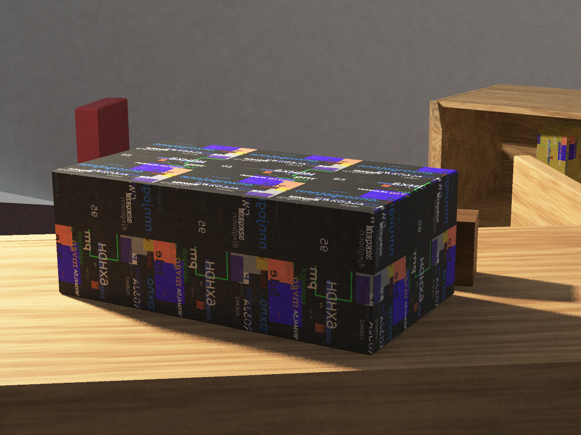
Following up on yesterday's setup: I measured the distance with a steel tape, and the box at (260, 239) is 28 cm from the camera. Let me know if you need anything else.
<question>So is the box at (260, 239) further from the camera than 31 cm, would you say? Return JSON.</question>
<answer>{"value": false}</answer>
